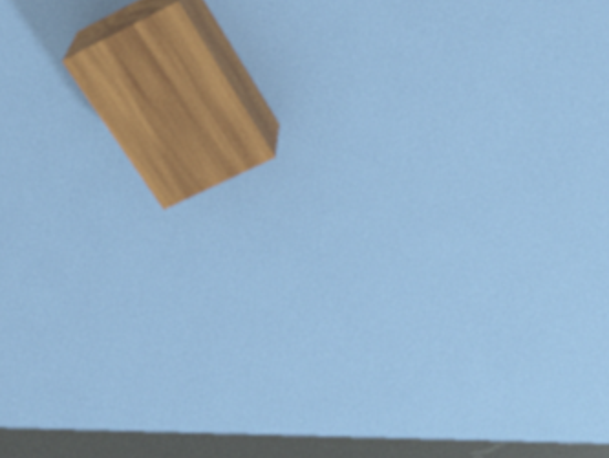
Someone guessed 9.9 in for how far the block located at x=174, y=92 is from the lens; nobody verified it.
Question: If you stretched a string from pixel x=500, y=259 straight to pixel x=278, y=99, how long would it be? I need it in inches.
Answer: That's roughly 3.4 in.

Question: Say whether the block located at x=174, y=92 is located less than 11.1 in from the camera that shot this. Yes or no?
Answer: No

